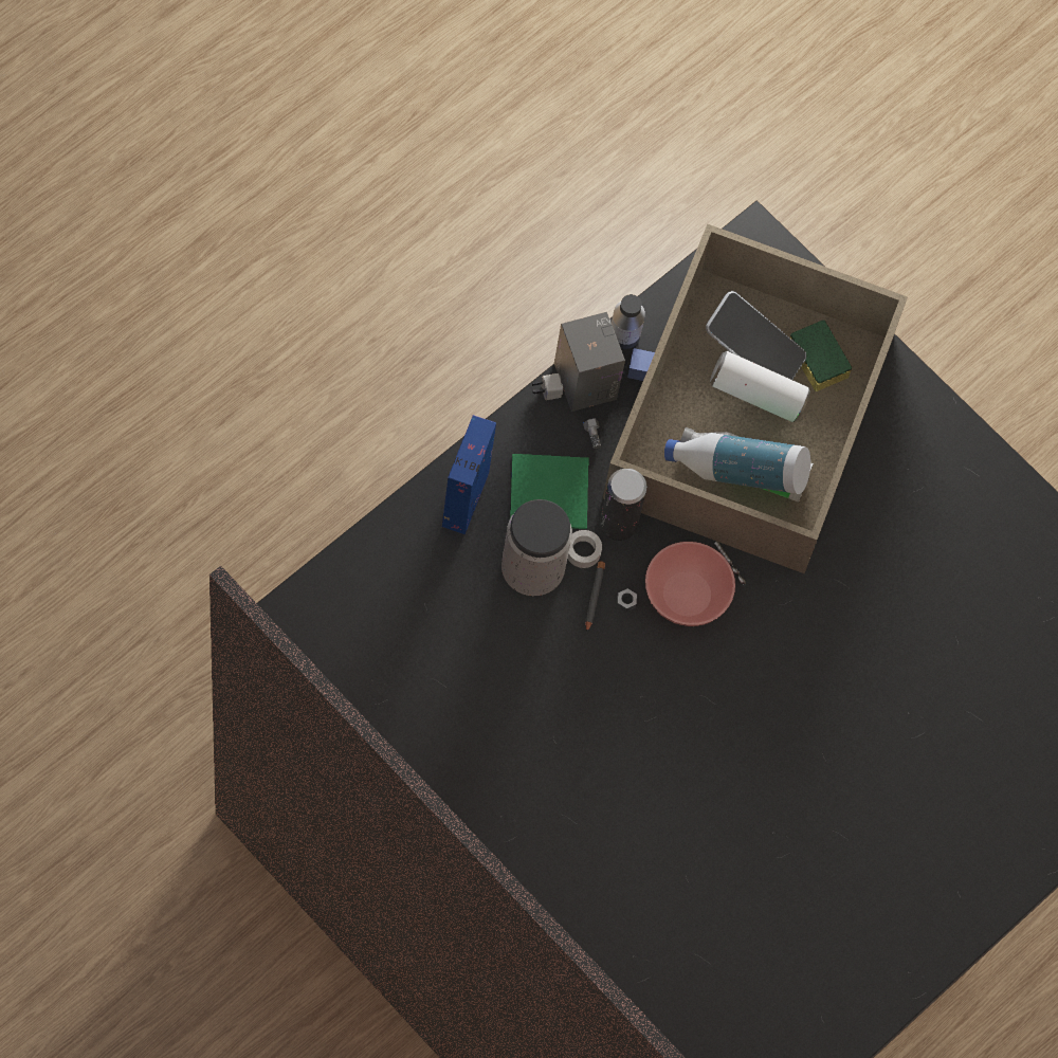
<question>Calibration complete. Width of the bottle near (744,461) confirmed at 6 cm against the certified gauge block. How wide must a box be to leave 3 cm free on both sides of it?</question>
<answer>12 cm</answer>
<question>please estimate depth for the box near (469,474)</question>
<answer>About 449 cm</answer>
